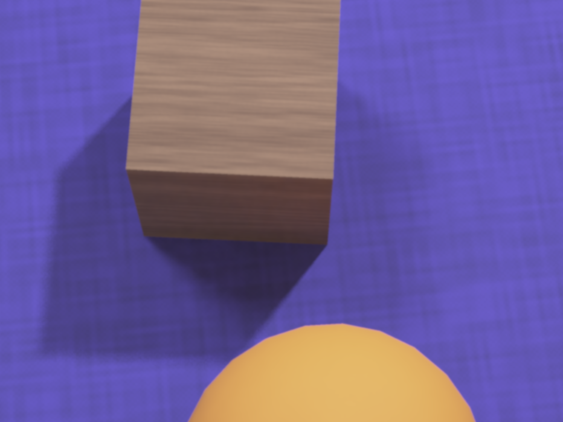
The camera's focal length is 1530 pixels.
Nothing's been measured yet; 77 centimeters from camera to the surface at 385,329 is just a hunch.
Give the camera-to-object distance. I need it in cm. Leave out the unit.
38.3
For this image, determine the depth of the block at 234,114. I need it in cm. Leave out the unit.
35.2
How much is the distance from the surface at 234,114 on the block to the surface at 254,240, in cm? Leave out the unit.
4.9
